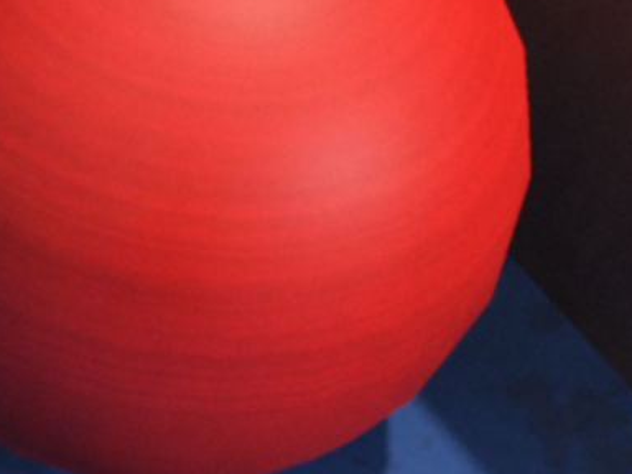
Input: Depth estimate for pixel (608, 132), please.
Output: It's roughly 472 mm from the lens.
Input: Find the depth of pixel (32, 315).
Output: Depth: 415 mm.
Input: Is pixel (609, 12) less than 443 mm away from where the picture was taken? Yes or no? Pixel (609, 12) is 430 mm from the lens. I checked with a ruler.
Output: yes
